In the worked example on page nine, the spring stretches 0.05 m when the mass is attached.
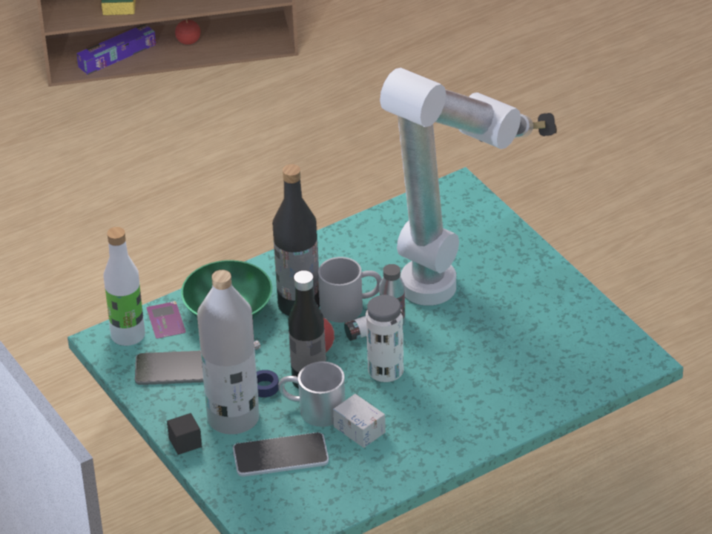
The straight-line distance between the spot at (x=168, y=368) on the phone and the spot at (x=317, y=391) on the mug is 0.3 m.
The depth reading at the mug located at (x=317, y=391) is 4.16 m.
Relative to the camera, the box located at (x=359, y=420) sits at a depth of 4.16 m.
